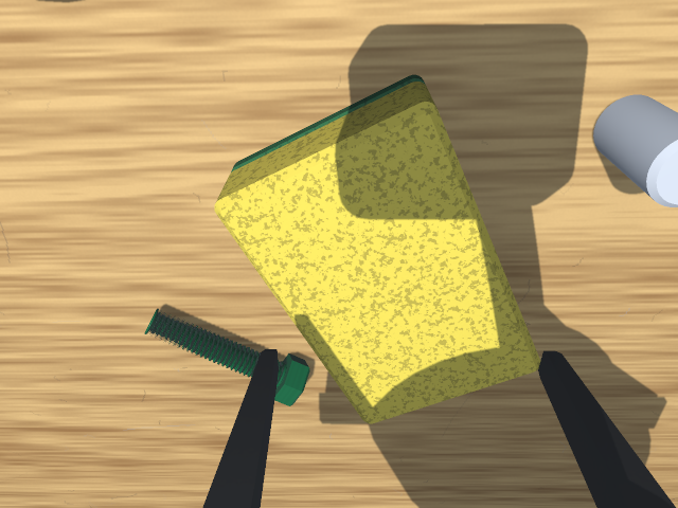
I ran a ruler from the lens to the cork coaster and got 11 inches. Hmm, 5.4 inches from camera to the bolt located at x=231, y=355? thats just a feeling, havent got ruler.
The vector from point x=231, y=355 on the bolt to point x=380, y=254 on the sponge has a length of 2.9 inches.
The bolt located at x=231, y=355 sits 7 inches from the camera.
